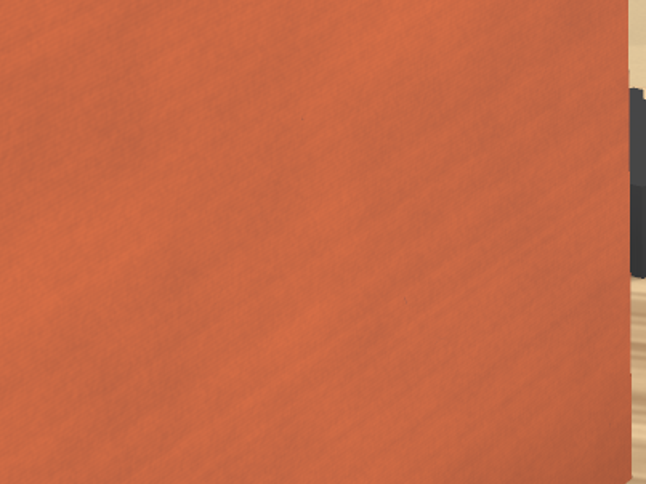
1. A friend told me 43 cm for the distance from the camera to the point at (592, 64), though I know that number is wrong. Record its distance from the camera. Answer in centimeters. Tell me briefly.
51.6 cm or so.
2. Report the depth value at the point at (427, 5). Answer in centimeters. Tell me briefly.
About 47.8 cm from the camera.
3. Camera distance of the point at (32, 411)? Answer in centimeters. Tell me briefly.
Depth: 42.5 cm.
